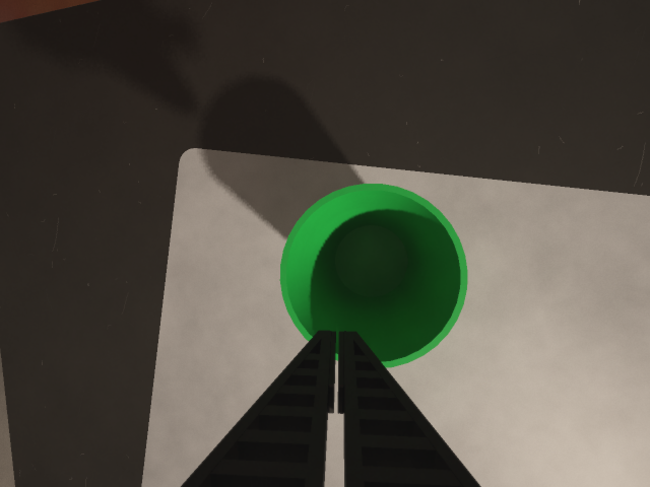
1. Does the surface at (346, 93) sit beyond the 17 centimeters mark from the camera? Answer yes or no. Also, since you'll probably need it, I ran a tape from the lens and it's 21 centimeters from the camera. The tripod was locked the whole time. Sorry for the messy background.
Yes.
